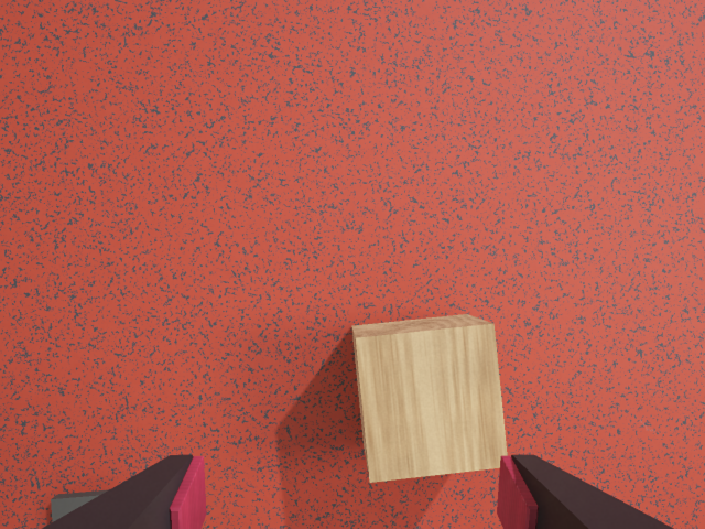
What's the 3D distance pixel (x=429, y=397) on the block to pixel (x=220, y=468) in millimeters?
Approximately 100 millimetres
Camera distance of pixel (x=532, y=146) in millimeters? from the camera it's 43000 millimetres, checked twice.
It looks closer to 248 millimetres, so I'd double-check that 43000 millimetres.
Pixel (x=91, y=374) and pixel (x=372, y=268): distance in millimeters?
Approximately 127 millimetres
